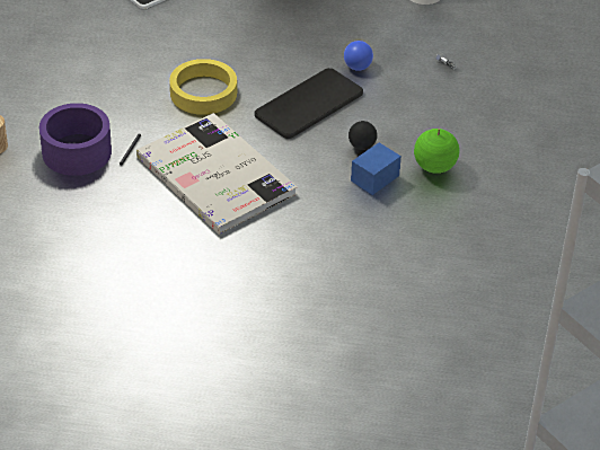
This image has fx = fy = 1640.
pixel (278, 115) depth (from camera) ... 7.5 feet
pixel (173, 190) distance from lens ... 7.2 feet
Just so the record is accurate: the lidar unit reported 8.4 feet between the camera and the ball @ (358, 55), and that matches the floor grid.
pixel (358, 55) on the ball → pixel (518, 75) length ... 0.8 feet
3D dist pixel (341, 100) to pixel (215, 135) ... 0.7 feet
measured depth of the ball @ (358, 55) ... 8.4 feet
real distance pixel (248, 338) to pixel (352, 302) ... 0.5 feet
